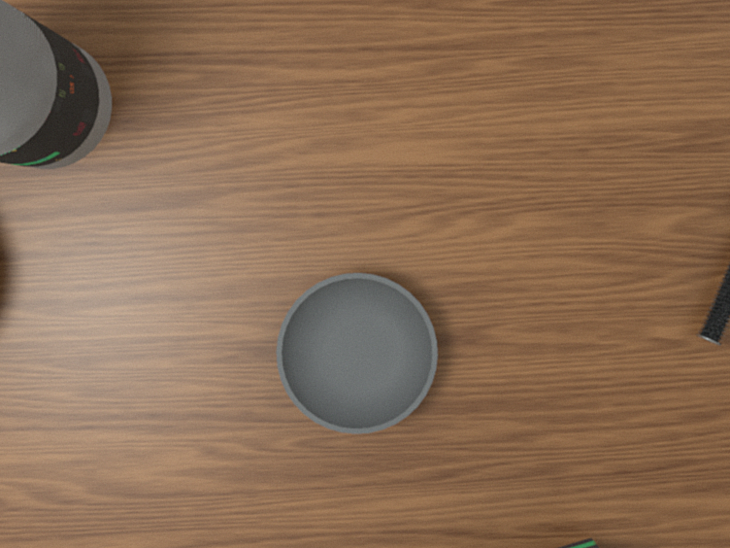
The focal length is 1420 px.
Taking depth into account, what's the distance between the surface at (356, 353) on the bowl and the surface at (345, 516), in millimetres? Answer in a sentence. From the surface at (356, 353) on the bowl to the surface at (345, 516) it is 96 millimetres.
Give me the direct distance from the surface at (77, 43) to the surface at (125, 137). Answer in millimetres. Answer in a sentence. In the real scene, the surface at (77, 43) and the surface at (125, 137) are separated by 61 millimetres, point to point.
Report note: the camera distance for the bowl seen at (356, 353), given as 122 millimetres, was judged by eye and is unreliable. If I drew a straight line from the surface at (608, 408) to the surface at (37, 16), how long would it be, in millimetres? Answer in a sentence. A straight line from the surface at (608, 408) to the surface at (37, 16) would be 403 millimetres long.
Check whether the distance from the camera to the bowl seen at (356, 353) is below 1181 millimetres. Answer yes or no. yes
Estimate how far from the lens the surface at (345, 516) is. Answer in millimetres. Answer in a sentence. Seen from the camera, the surface at (345, 516) lies at a depth of 834 millimetres.
